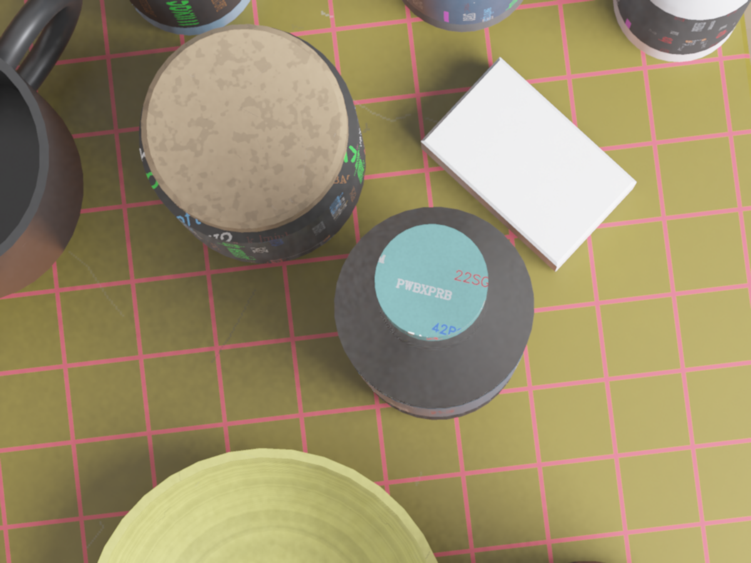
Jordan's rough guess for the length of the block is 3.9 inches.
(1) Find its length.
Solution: about 2.5 inches
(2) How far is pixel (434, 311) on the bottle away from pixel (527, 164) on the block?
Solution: about 8.7 inches
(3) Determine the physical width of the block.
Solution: about 1.6 inches
